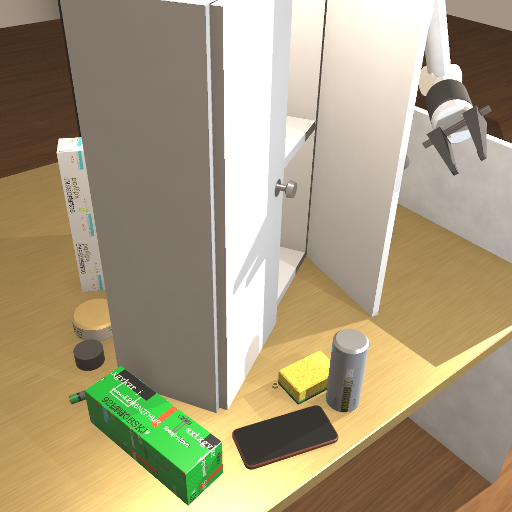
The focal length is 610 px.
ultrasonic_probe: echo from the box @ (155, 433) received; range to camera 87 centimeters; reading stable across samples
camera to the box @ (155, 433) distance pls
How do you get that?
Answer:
Depth = 87.0 cm (as stated)
There's nothing to calculate: the depth is 87.0 cm.
